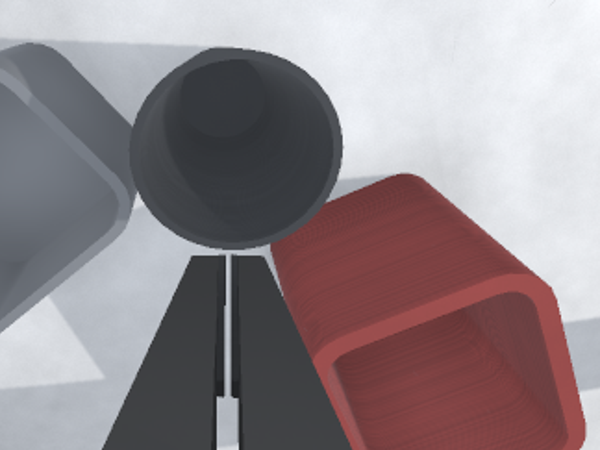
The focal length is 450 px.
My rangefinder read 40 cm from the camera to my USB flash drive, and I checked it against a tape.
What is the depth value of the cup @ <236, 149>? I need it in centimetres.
20.8 cm
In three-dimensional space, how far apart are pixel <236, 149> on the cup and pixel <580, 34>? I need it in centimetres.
17.9 cm
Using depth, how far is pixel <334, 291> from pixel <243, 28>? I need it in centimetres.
12.3 cm
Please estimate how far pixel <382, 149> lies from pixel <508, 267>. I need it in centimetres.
8.8 cm
